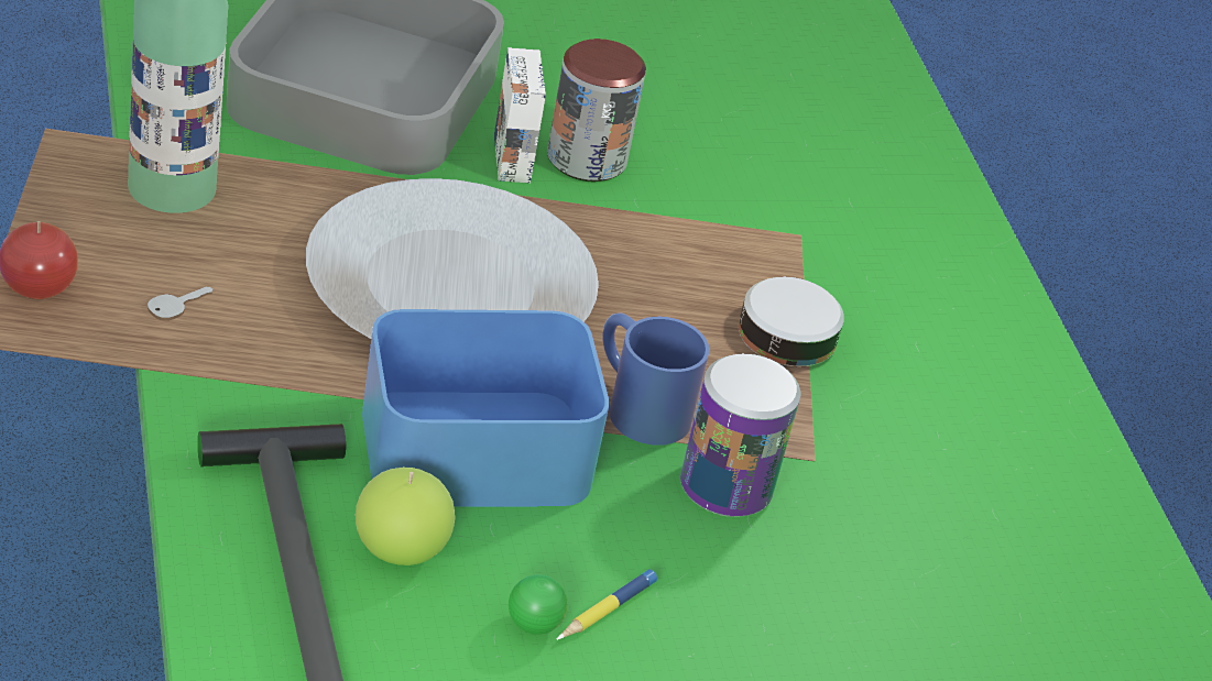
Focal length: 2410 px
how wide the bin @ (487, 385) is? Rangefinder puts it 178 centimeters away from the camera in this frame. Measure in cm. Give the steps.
Depth ≈ 178.0 cm (given)
Opposite edges: (363, 408), (608, 408)
Size in the image = 608 - 363 = 245 px
Real size = depth * size in the image / focal length = 178.0 * 245 / 2410 = 18.1 cm
